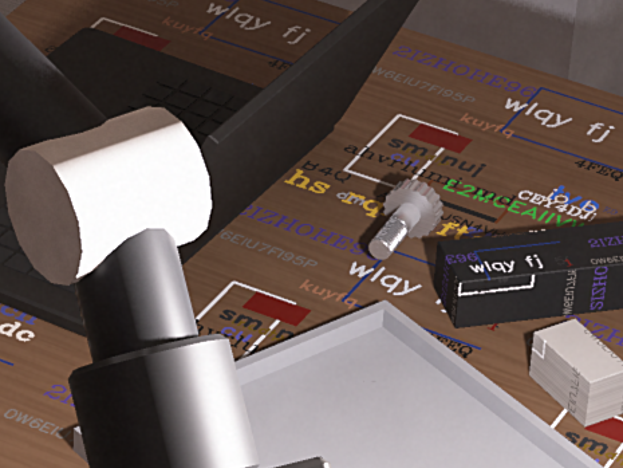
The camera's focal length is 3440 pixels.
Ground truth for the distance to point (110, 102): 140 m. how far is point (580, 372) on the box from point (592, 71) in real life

About 1.26 m.

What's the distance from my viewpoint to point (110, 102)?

Roughly 2.39 m. The 140 m figure must have the wrong number or unit.

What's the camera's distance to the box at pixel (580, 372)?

2.12 m, roughly.

